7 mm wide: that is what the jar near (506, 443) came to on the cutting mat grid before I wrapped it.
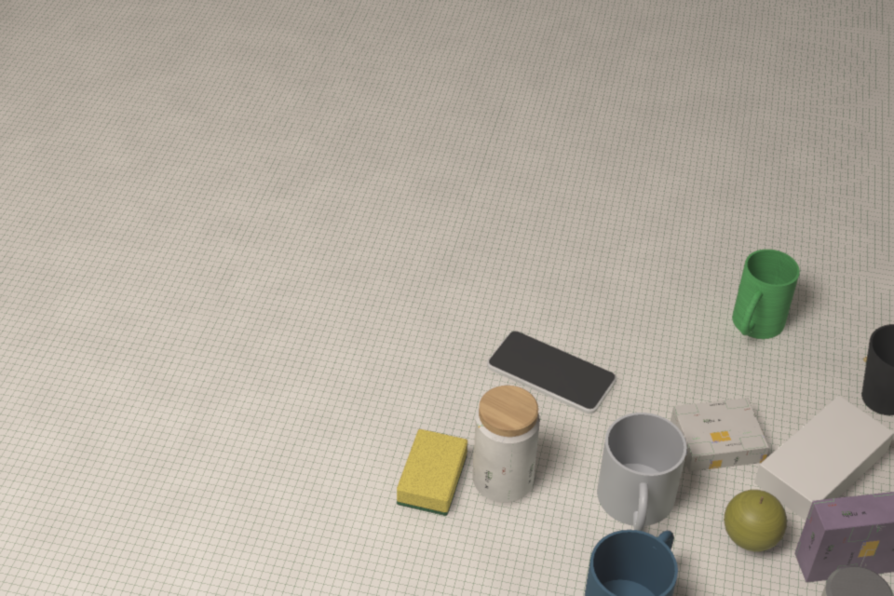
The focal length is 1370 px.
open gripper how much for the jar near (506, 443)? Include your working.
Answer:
7 mm can't be right, so I'll go by the picture.
Distance ≈ 149.1 cm
Edges: (474, 440), (536, 446)
Span in the image = √((536 − 474)² + (446 − 440)²) = 62 px
Actual span = distance × span in the image ÷ focal length = 149.1 × 62 ÷ 1370 = 6.7 cm
